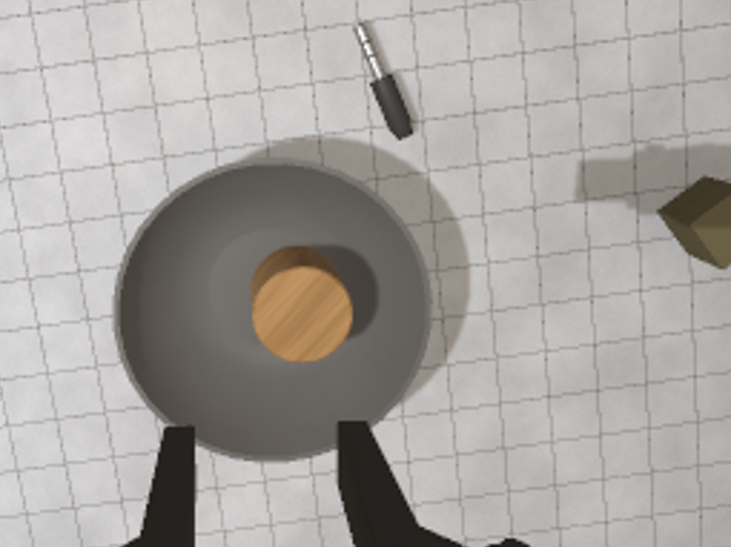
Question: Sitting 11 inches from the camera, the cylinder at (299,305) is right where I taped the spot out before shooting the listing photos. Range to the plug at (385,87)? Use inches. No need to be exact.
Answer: 11 inches

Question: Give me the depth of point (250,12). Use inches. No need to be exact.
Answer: 11 inches

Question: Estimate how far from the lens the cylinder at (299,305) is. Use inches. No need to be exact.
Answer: 11 inches

